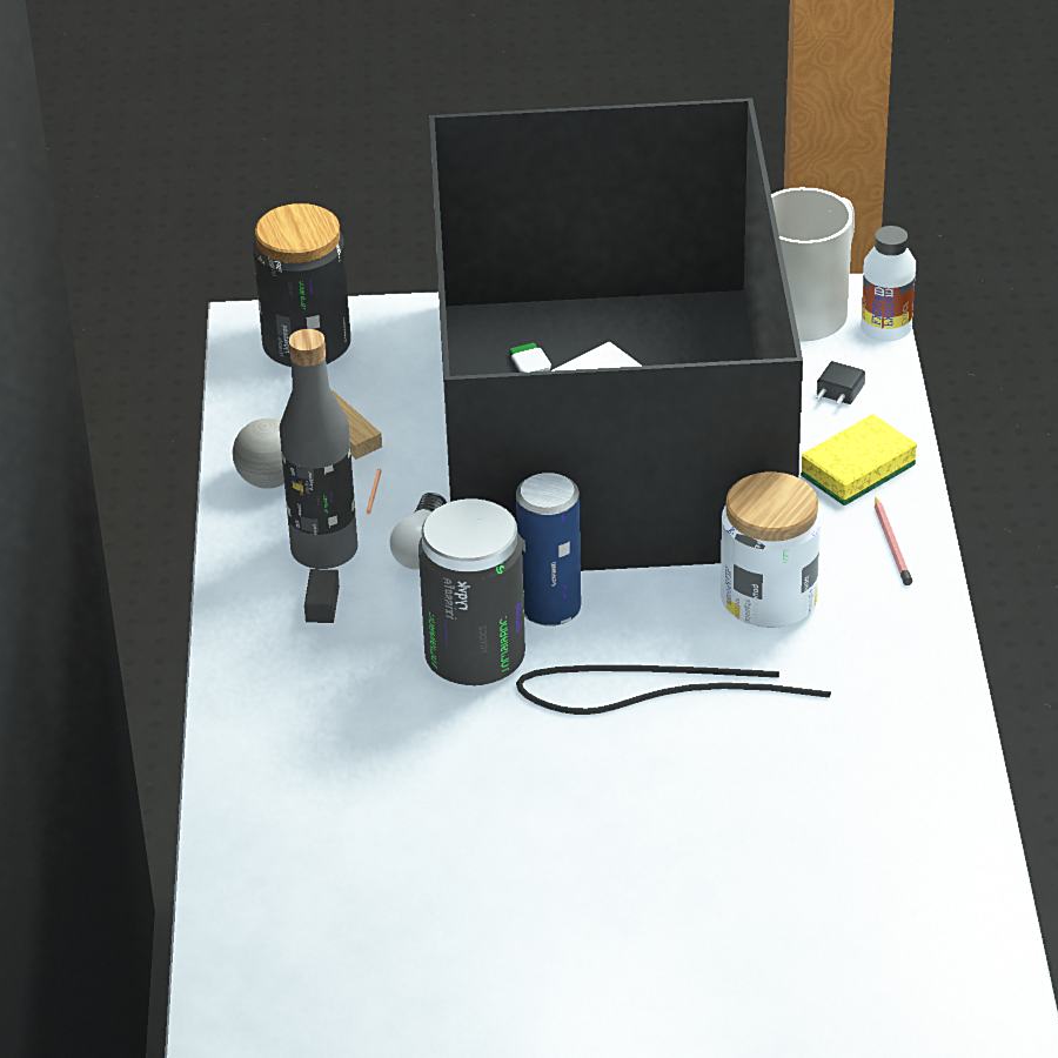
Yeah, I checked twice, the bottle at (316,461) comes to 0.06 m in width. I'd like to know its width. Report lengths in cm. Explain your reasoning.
Actual size ~ 6.0 cm (as stated)
There's nothing to calculate: the width is 6.0 cm.
